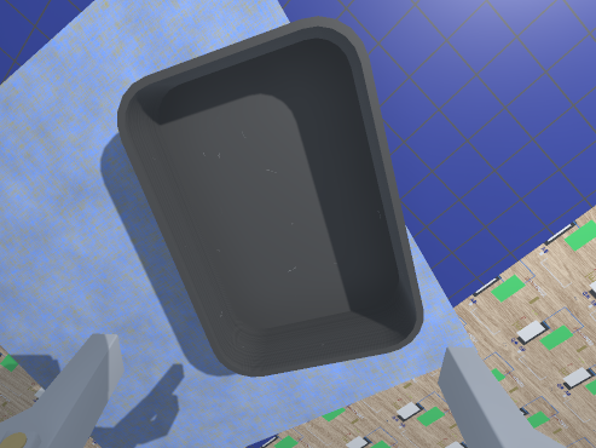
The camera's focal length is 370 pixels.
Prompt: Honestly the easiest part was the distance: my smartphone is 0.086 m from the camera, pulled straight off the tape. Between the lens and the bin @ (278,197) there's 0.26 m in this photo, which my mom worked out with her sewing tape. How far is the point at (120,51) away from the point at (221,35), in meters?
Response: Straight line: 0.067 m.

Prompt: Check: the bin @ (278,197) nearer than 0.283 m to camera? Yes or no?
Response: yes

